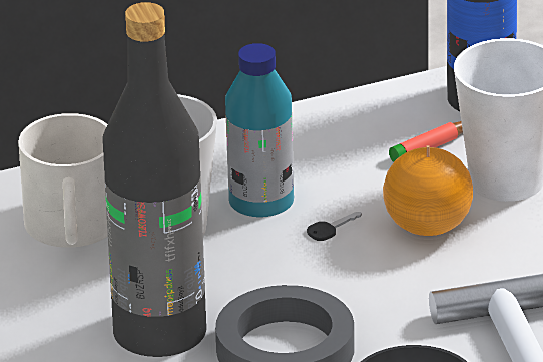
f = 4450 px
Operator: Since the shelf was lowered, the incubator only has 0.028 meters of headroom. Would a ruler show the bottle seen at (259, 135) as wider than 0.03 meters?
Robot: yes
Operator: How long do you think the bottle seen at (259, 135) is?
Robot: That's around 0.15 meters.
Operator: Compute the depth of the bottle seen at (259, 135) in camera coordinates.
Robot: Roughly 3.69 meters from the viewpoint.
